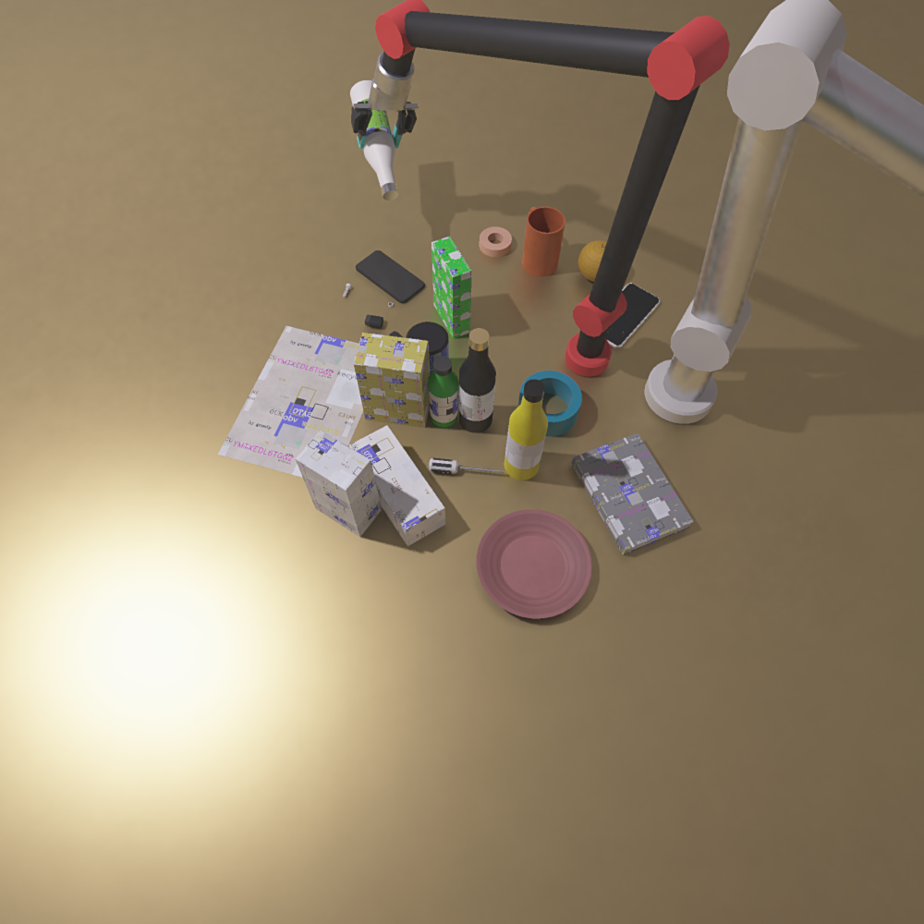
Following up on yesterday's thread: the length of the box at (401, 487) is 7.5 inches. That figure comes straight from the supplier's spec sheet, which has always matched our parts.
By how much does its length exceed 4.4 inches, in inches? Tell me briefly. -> Going by the figure you gave, it's 3.1 inches.
